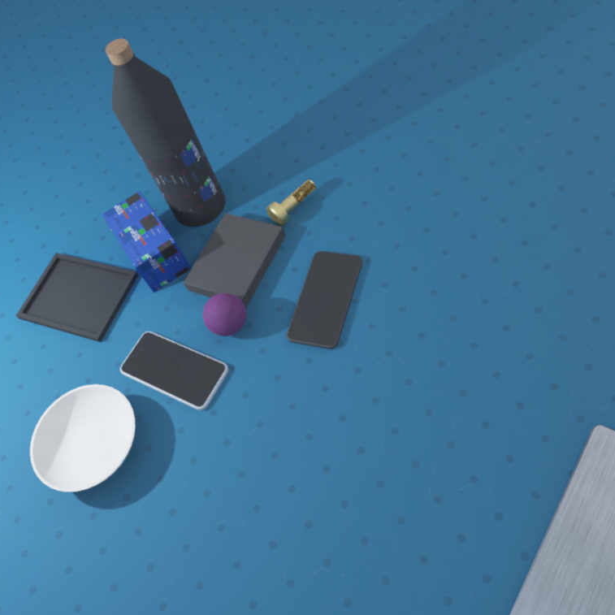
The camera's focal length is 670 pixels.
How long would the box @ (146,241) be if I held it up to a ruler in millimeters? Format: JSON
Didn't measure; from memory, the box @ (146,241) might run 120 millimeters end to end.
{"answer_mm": 147}
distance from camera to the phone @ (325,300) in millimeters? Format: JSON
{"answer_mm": 941}
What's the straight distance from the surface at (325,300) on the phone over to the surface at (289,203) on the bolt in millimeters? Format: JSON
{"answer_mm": 177}
